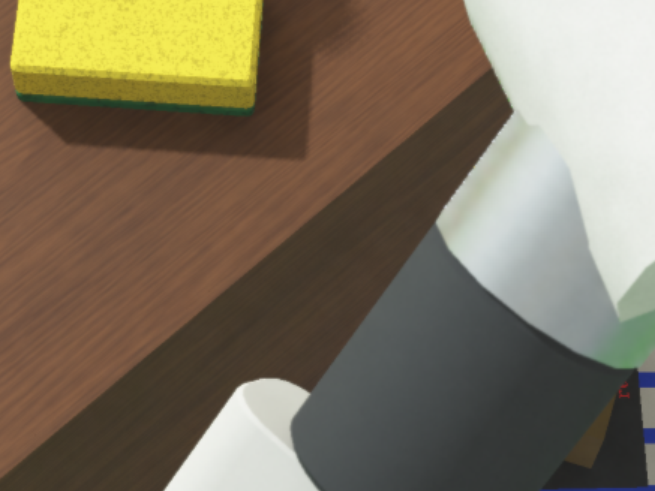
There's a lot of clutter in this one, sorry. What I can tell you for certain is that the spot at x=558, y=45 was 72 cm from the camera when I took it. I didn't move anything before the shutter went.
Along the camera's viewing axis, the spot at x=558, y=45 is 72 cm out.
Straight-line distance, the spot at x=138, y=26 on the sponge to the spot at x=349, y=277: 19.7 cm.
